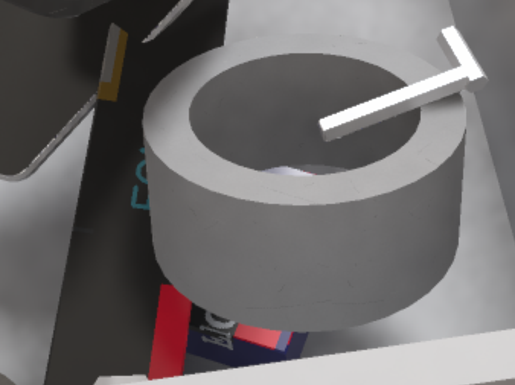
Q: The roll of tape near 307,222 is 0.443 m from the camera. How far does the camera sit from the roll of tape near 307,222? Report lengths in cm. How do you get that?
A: Distance from the camera ≈ 44.3 cm (as stated)
So the depth is 44.3 cm.
